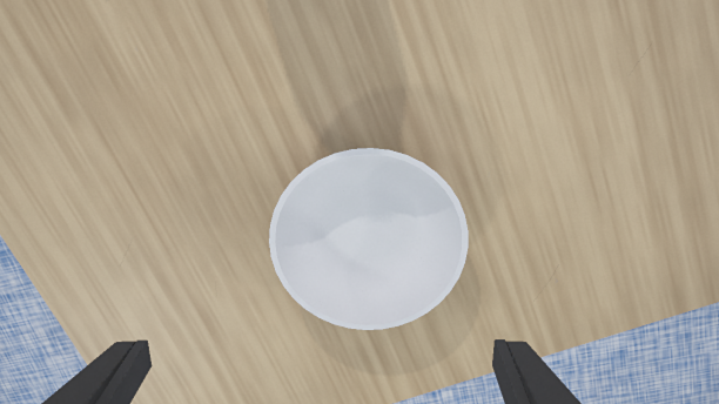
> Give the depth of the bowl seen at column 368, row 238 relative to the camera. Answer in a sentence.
The distance between the lens and the bowl seen at column 368, row 238 is 11.9 inches.
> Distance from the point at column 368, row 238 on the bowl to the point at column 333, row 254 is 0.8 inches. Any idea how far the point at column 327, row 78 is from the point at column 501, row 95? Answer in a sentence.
Between the point at column 327, row 78 and the point at column 501, row 95, the distance is 3.3 inches.
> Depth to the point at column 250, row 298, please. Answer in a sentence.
The distance between the lens and the point at column 250, row 298 is 12.1 inches.
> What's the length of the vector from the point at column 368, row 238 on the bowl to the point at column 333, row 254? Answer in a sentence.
The segment joining the point at column 368, row 238 on the bowl and the point at column 333, row 254 has a length of 0.8 inches.
